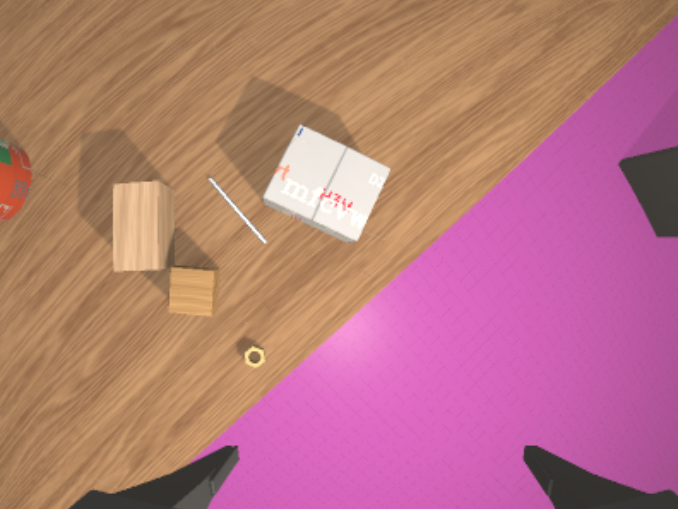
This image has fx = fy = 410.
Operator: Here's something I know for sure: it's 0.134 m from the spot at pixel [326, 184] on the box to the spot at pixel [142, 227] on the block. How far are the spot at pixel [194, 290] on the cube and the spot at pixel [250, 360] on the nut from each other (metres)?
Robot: around 0.076 m
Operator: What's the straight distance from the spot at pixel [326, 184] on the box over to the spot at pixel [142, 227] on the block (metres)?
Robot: 0.134 m
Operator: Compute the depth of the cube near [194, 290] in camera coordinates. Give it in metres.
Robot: around 0.288 m
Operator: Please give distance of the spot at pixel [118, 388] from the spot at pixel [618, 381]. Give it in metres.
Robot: around 1.807 m
